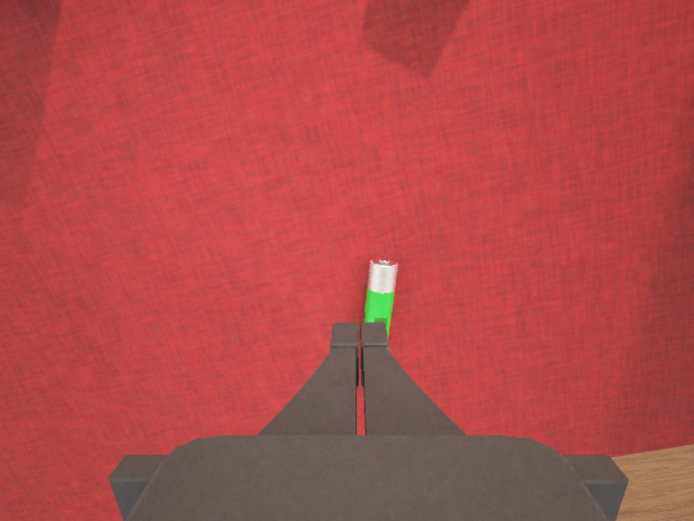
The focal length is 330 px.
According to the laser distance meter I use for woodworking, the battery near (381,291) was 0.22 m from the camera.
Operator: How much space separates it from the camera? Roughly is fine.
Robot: 0.22 m
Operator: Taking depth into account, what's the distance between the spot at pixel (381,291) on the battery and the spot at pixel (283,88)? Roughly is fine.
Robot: 0.14 m
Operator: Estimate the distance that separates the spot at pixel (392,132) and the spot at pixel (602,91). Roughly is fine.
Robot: 0.13 m
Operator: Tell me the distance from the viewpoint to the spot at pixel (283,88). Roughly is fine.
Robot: 0.2 m
